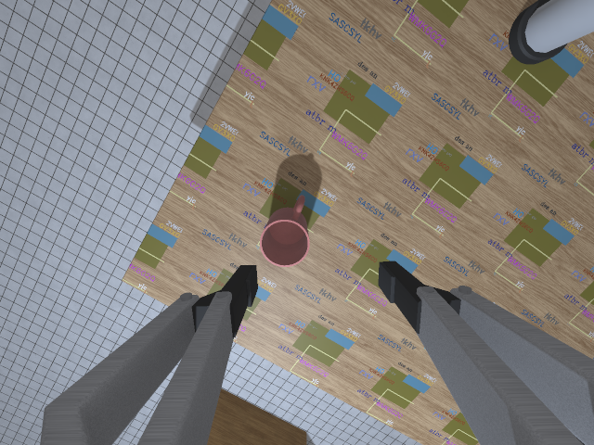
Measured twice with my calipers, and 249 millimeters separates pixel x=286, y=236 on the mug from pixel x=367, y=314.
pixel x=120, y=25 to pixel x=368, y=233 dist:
1258 millimeters
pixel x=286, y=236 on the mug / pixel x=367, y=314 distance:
249 millimeters
